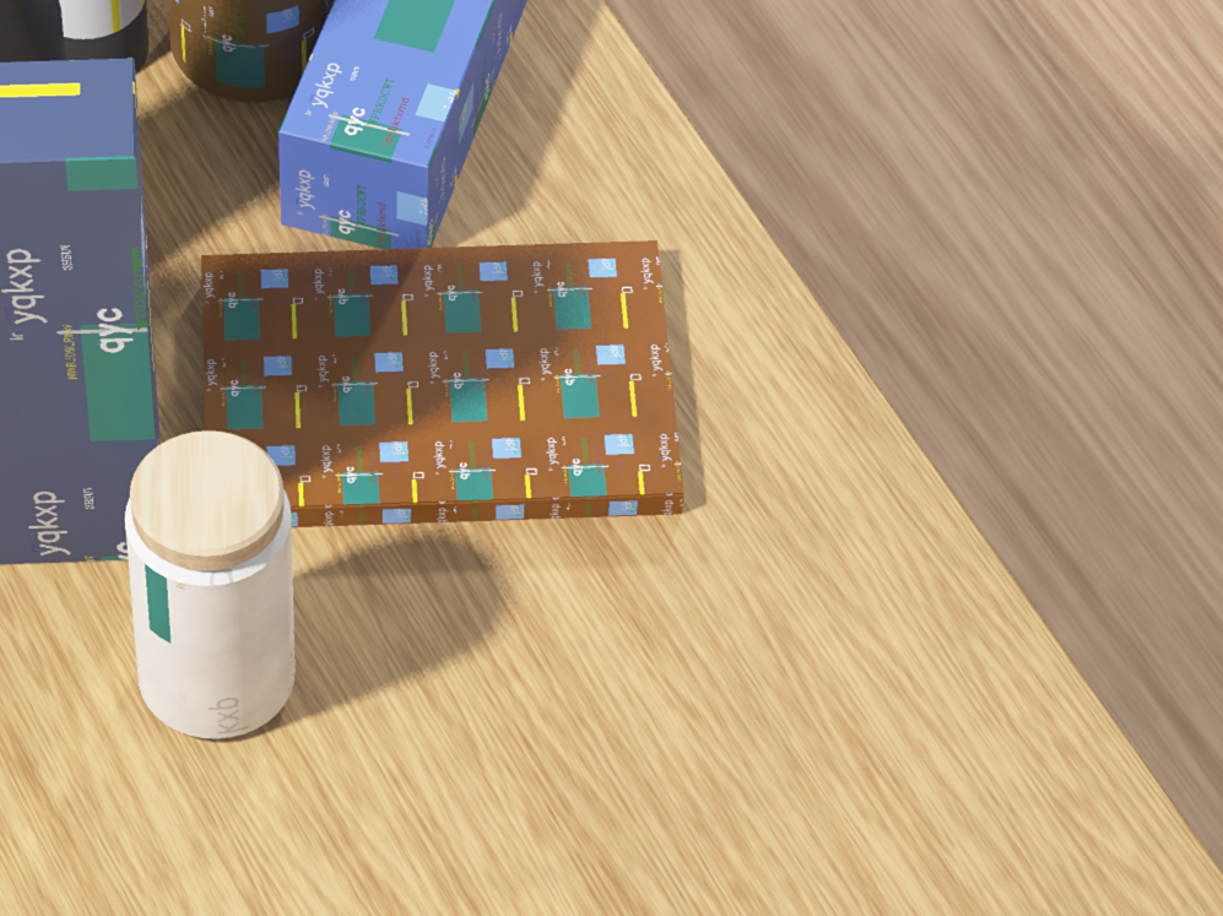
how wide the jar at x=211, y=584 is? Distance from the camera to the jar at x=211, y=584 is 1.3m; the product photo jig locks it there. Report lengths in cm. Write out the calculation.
Distance ≈ 130.0 cm (given)
Edges: (131, 590), (293, 578)
Size in the image = √((293 − 131)² + (590 − 578)²) = 162 px
Focal length ≈ 4240 px
Real size = distance × size in the image ÷ focal length = 130.0 × 162 ÷ 4240 = 5.0 cm
